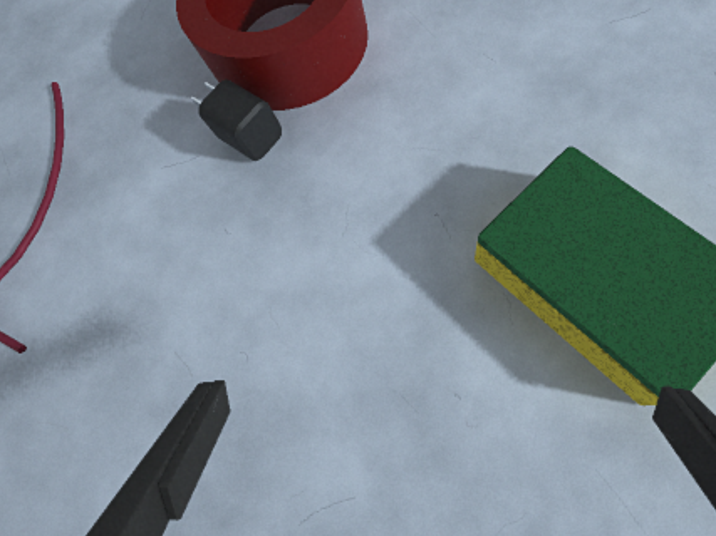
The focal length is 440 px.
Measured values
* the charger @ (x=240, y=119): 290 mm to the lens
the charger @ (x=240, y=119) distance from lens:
290 mm.
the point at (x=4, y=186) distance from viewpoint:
363 mm.
